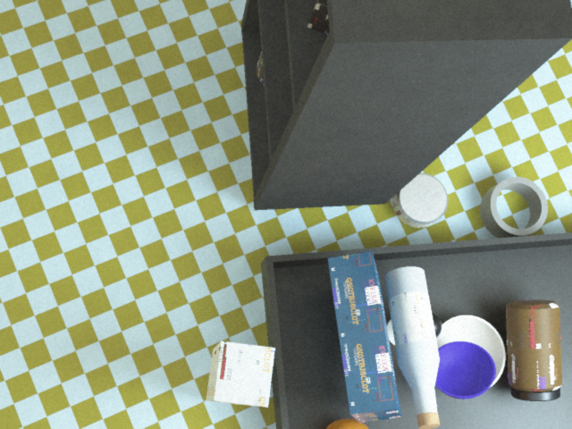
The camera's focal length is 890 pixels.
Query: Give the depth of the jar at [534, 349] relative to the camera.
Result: 133.1 centimeters, roughly.
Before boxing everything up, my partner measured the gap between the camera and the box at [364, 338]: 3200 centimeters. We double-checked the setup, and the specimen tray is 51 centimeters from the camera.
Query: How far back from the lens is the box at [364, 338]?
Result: That 3200 centimeters doesn't fit this picture. I'd estimate 118.3 centimeters.
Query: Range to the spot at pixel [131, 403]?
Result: 132.4 centimeters or so.
